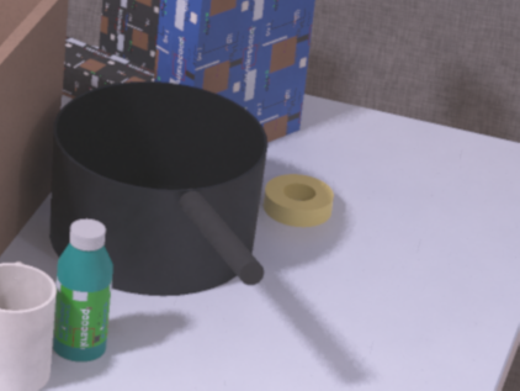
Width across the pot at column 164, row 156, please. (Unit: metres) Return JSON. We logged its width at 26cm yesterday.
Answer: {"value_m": 0.26}
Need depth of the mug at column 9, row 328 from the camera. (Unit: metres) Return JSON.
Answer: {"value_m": 3.07}
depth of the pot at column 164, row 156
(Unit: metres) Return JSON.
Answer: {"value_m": 3.52}
